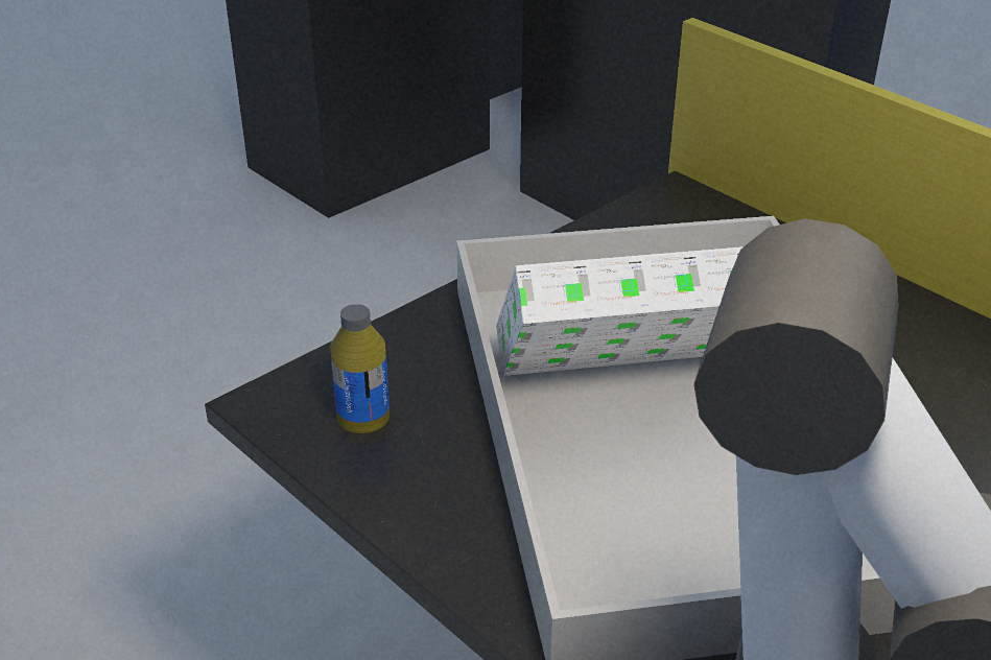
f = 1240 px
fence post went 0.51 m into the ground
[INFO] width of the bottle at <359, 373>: 0.05 m.
